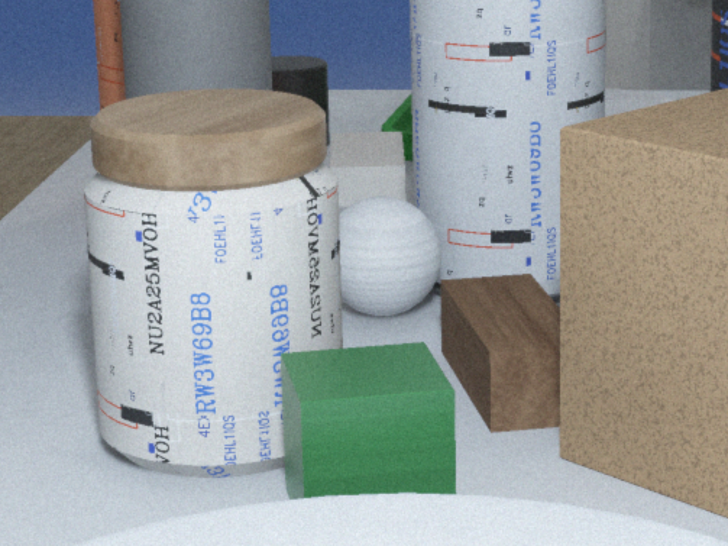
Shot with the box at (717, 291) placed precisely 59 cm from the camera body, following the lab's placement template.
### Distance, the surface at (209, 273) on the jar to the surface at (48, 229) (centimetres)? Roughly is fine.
I get 34 cm.

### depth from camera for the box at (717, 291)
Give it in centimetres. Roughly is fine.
The answer is 59 cm.

